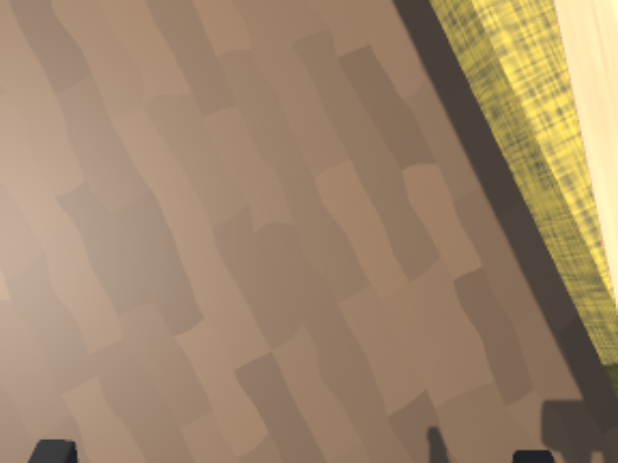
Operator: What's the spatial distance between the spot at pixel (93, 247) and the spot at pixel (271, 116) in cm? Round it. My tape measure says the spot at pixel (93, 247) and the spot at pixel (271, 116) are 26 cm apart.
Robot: 26
